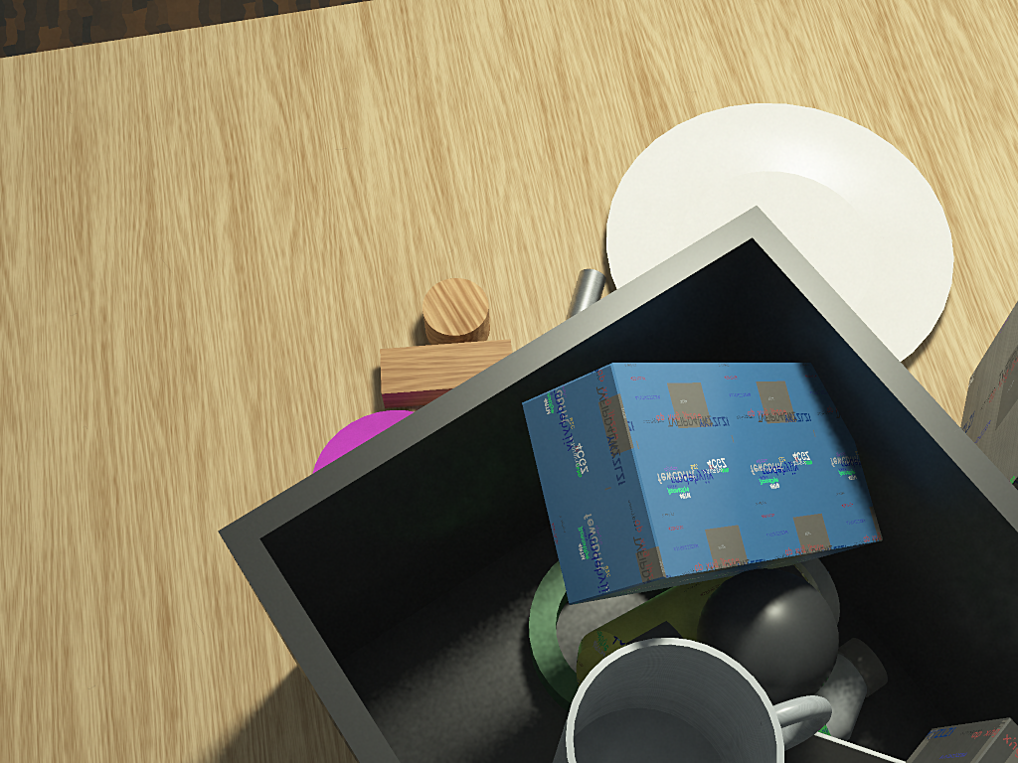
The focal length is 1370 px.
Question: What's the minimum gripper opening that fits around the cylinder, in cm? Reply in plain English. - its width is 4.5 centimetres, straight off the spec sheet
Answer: I'll go with the given 4.5 centimetres.

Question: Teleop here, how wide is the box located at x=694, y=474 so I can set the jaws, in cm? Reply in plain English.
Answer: 10.4 centimetres

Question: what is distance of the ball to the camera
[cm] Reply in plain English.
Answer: The camera is 67.9 centimetres from the ball.

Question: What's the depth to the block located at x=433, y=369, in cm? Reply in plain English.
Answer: It's 93.4 centimetres away.

